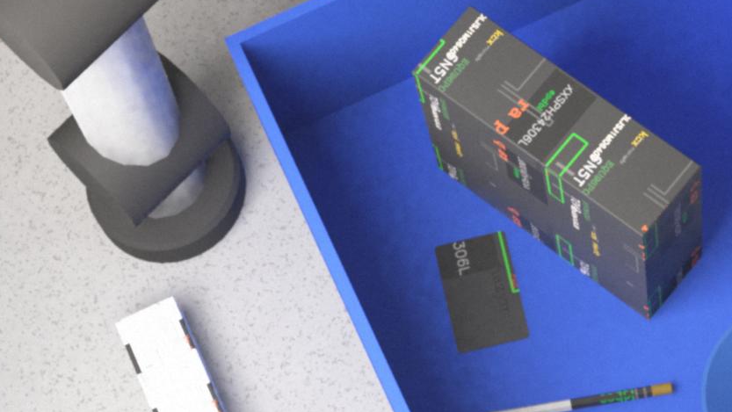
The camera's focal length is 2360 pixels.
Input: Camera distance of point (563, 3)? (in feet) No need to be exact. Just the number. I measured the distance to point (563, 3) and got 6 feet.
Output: 6
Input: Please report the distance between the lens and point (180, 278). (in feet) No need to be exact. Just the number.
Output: 6
